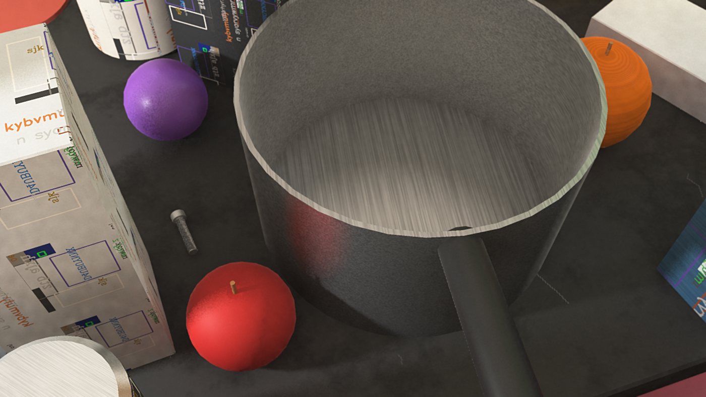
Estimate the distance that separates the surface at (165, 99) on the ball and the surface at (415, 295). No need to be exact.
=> 8in
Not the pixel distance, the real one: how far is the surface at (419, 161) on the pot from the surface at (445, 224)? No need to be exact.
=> 2in
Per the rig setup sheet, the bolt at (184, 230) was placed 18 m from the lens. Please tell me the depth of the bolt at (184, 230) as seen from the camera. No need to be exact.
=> I think there's been a mix-up: it looks like 18in, not 18 m.
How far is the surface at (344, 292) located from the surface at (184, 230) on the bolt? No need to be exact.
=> 5in
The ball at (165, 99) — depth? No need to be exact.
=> 18in
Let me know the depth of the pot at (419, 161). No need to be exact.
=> 19in
